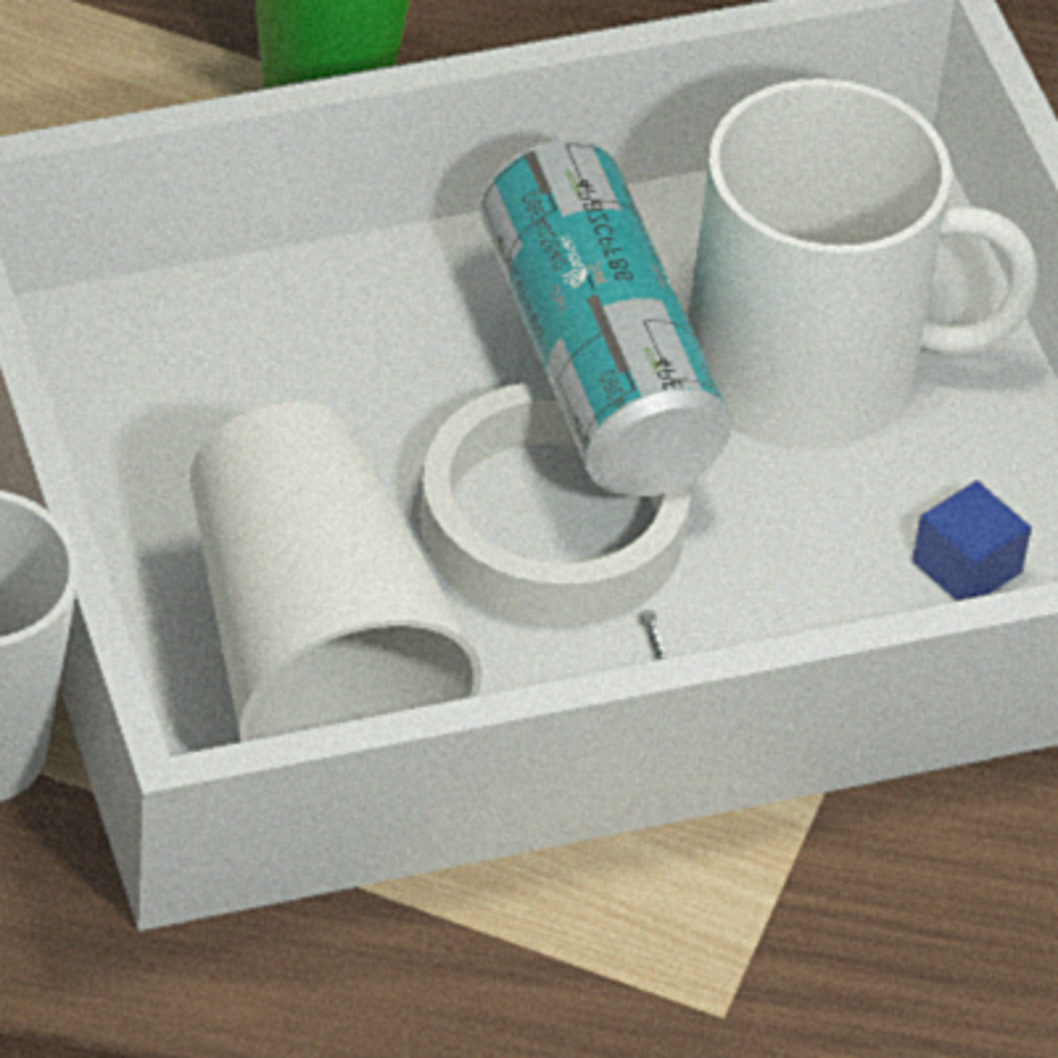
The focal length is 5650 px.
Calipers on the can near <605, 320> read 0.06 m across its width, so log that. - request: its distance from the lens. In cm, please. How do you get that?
Actual size = 6.0 cm (your figure)
Edges: (536, 349), (671, 288)
Apparent size = √((671 - 536)² + (349 - 288)²) = 148 px
Distance = focal length × actual size / apparent size = 5650 × 6.0 / 148 = 229.1 cm
